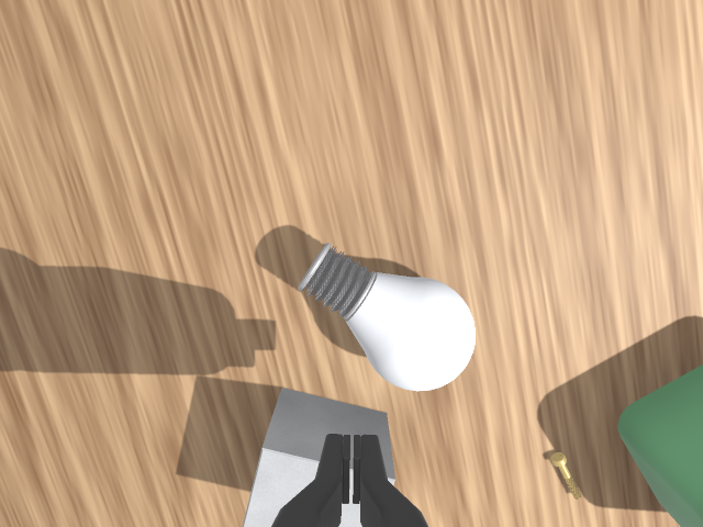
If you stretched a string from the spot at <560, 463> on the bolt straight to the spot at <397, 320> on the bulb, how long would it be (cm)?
Approximately 13.3 centimetres.

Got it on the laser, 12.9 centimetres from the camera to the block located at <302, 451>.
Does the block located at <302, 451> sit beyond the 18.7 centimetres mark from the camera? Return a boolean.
false

